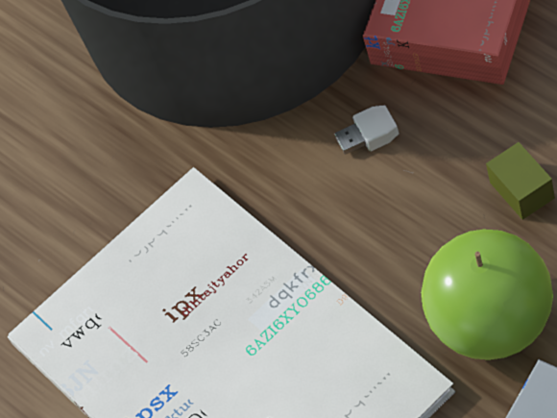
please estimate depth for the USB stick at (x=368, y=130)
1023 mm
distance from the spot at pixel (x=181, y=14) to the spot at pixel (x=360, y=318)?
218 mm
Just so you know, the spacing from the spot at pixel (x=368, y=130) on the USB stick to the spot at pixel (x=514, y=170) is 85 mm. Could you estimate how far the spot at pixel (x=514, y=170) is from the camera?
1021 mm
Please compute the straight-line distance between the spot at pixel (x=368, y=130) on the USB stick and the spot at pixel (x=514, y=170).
85 mm
